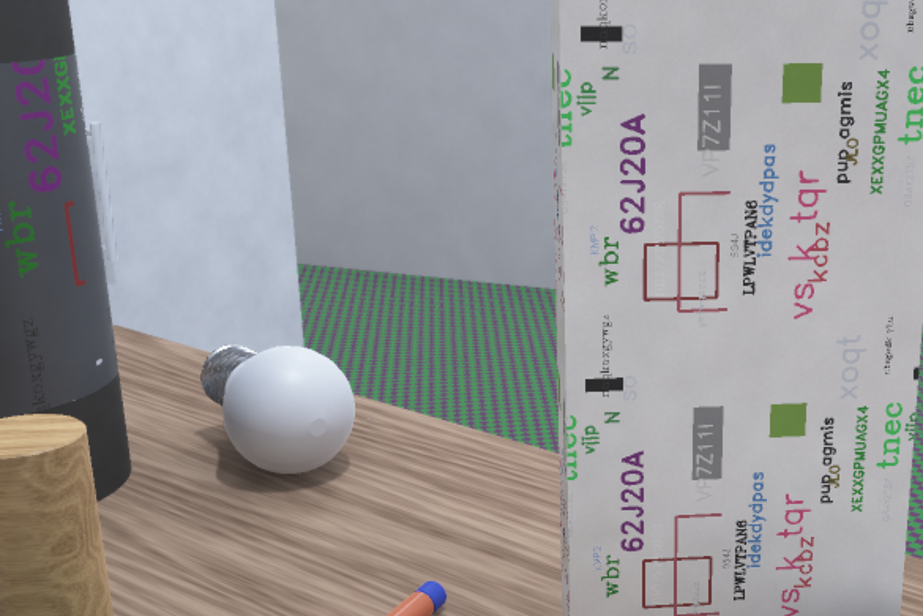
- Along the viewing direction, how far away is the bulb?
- It's 478 mm away.
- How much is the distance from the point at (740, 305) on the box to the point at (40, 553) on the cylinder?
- Somewhere around 170 mm.
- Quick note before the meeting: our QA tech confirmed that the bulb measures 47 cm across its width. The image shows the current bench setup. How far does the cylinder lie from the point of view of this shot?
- Maybe 291 mm.
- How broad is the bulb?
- It looks closer to 47 mm, so I'd double-check that 47 cm.
